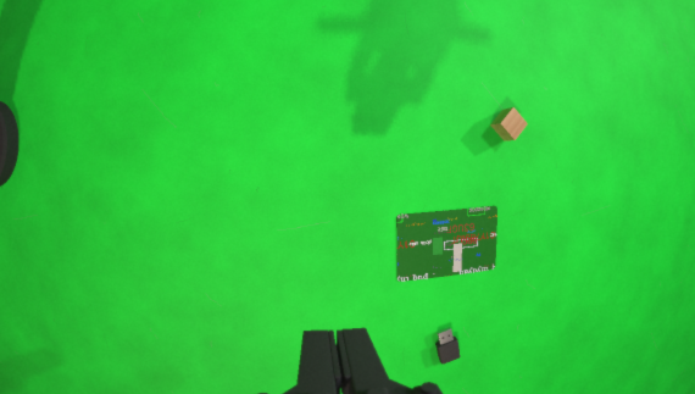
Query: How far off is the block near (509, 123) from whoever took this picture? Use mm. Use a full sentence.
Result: Measured from the camera, the block near (509, 123) is 257 mm away.
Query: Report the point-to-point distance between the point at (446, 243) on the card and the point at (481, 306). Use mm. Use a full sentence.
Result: A straight line from the point at (446, 243) on the card to the point at (481, 306) would be 70 mm long.
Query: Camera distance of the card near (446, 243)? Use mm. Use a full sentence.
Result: The distance between the lens and the card near (446, 243) is 282 mm.
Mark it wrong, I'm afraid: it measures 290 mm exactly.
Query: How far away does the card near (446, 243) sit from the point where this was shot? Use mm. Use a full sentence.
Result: The z-distance from the camera to the card near (446, 243) is 290 mm.
